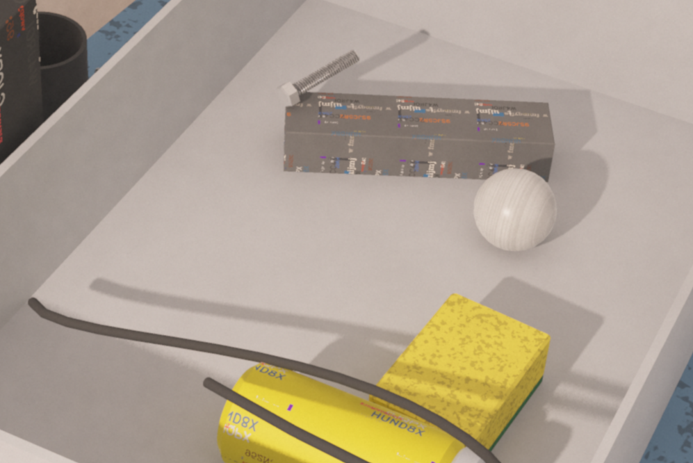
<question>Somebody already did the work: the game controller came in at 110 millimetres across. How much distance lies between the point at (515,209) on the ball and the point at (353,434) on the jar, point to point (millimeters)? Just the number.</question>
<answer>246</answer>
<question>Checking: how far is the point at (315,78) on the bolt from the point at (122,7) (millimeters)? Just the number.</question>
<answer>819</answer>
